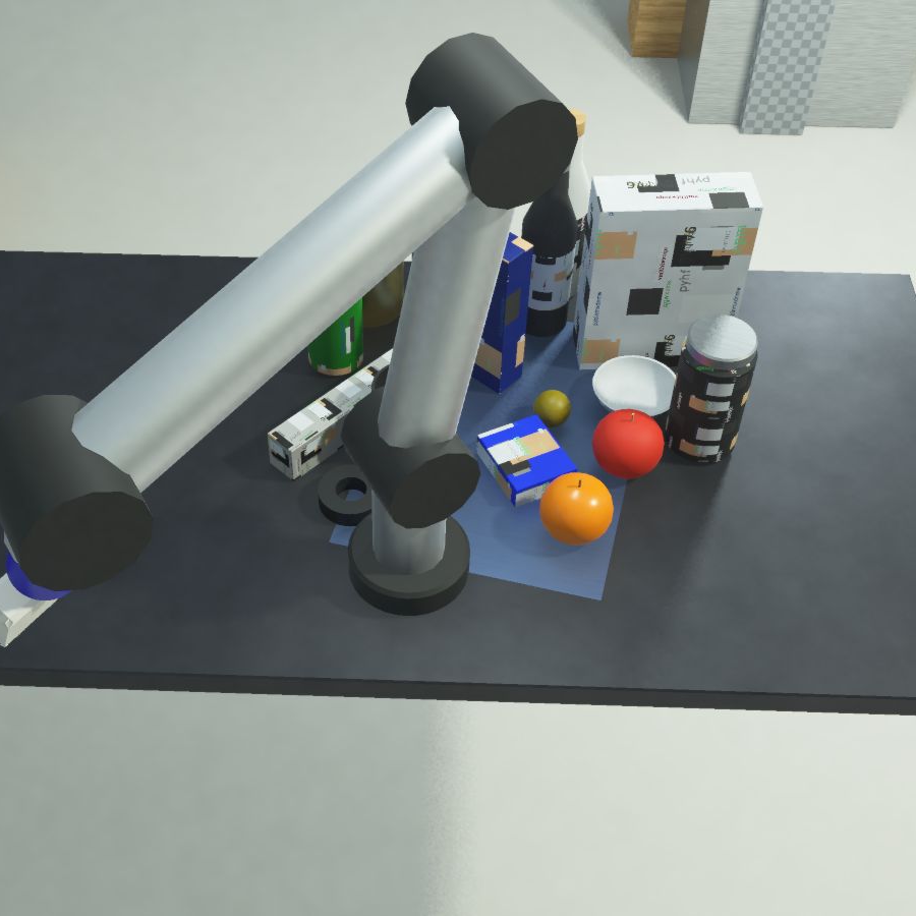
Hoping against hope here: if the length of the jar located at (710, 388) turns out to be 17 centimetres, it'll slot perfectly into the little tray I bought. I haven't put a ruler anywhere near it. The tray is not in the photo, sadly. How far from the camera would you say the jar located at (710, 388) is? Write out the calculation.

True size ≈ 15.7 cm
Edge pixels: (692, 460), (728, 316)
Apparent size = sqrt((728 - 692)^2 + (460 - 316)^2) = 148 px
Focal length ≈ 1410 px
Depth = focal length * true size / apparent size = 1410 * 15.7 / 148 = 149.6 cm
